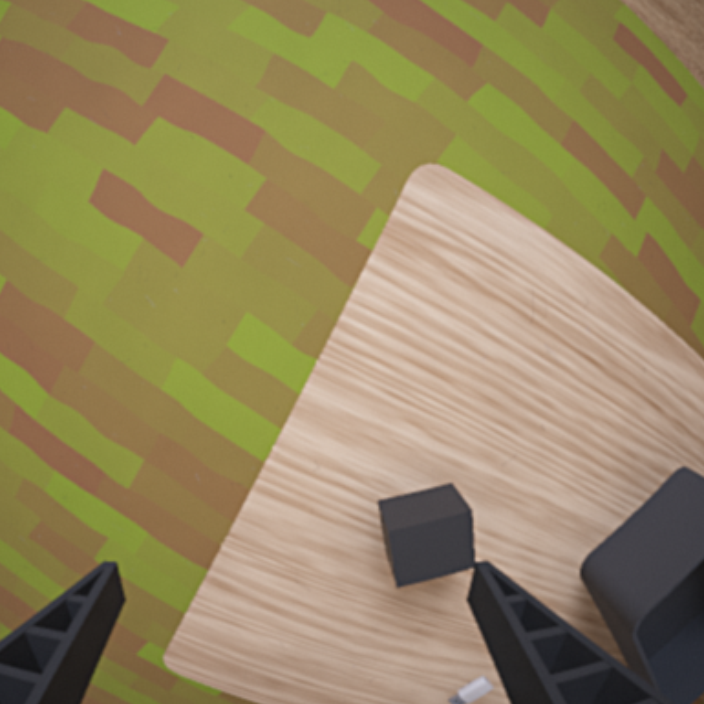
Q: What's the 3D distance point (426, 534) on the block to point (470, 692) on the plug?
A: About 16.8 centimetres.
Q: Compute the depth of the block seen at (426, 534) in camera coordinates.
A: About 20.9 centimetres.
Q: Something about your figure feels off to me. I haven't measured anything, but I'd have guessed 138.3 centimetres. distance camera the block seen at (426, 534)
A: About 20.9 centimetres.
